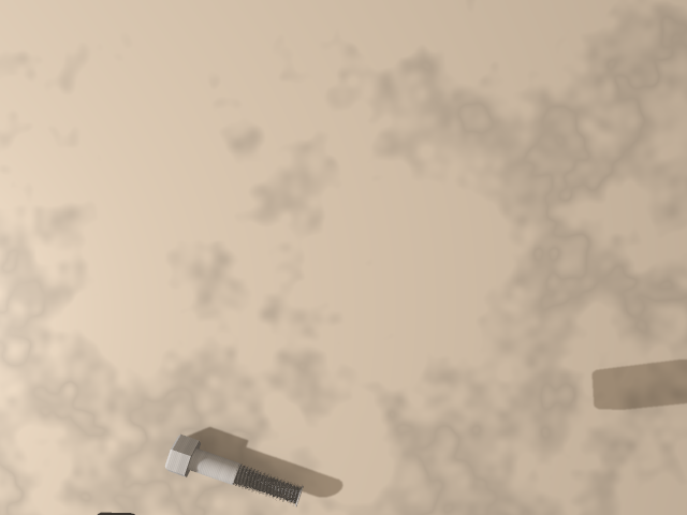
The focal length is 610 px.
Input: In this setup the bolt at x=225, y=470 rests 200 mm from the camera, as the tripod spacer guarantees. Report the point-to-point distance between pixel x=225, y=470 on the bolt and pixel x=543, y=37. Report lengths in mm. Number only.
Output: 175
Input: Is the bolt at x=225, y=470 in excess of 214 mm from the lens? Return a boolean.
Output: false
